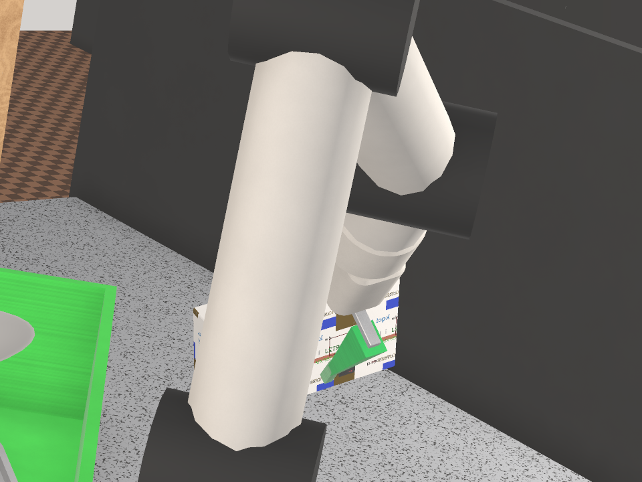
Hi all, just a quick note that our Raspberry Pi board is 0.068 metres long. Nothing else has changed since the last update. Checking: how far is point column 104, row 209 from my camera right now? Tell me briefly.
About 2.09 metres.
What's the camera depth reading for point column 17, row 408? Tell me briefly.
Maybe 1.55 metres.
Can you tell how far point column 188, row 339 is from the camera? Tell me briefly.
It's roughly 1.78 metres from the lens.
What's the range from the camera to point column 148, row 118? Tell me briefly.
Roughly 2.03 metres from the viewpoint.
